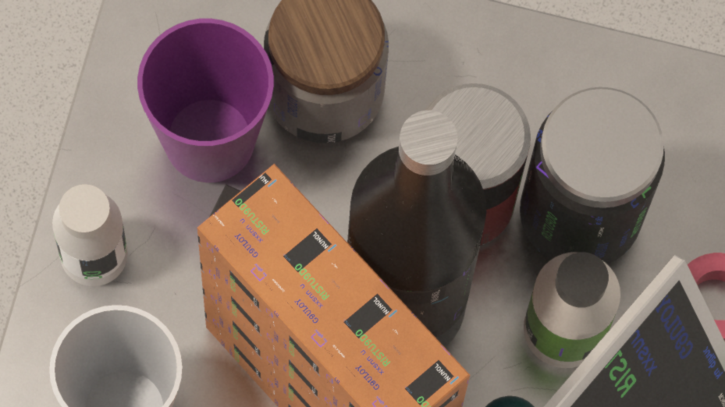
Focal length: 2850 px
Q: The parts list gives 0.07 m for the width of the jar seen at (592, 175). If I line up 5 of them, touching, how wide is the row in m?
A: 0.35 m
